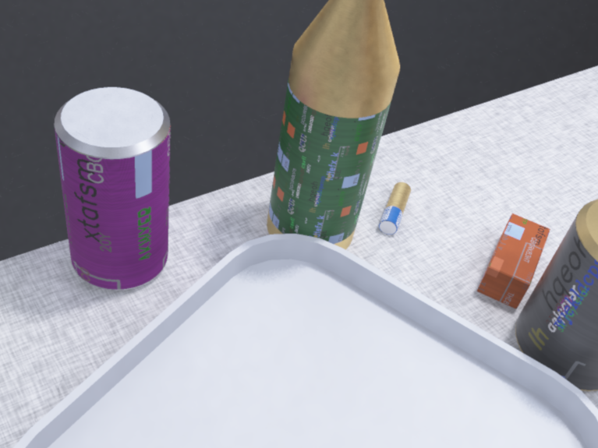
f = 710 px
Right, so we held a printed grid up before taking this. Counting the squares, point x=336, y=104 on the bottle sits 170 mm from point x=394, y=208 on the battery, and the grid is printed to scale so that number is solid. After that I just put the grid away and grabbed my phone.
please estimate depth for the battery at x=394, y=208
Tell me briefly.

The depth of the battery at x=394, y=208 is 634 mm.

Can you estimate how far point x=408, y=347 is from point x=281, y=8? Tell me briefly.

Between point x=281, y=8 and point x=408, y=347, the distance is 2830 mm.

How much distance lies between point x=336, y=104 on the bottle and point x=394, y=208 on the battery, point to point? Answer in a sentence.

Measured point to point, point x=336, y=104 on the bottle and point x=394, y=208 on the battery are 170 mm apart.

